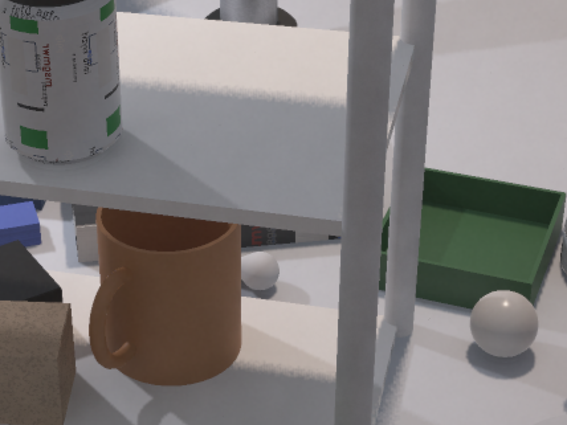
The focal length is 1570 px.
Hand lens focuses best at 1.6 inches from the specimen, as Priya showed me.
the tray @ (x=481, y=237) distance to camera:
45.1 inches.
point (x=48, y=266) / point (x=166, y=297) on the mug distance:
7.4 inches.
